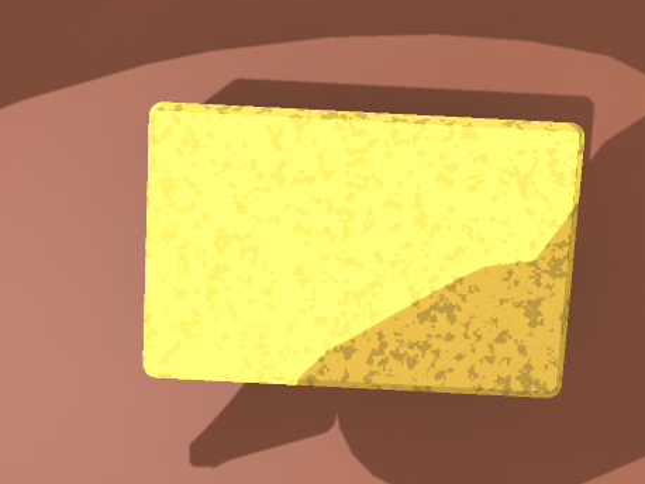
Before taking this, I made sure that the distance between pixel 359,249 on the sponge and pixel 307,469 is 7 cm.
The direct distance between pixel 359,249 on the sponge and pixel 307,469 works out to 7 cm.
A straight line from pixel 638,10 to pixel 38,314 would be 17 cm long.
